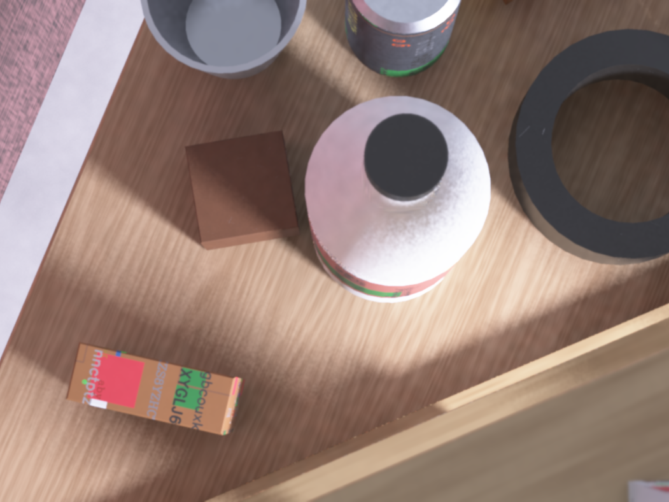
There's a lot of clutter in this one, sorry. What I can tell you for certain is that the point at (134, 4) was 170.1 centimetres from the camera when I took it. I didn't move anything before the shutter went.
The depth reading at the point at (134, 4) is 170.1 centimetres.
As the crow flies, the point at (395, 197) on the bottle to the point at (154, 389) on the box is 20.3 centimetres.
